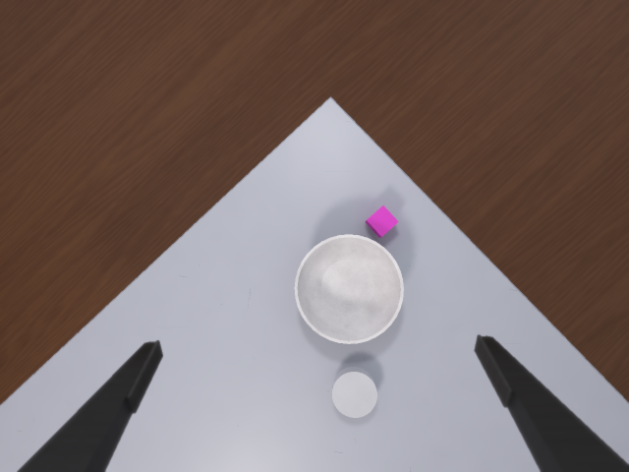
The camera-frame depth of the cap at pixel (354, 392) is 415 mm.
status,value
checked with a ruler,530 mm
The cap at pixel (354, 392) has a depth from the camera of 530 mm.
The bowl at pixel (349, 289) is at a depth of 558 mm.
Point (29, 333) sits 1610 mm from the camera.
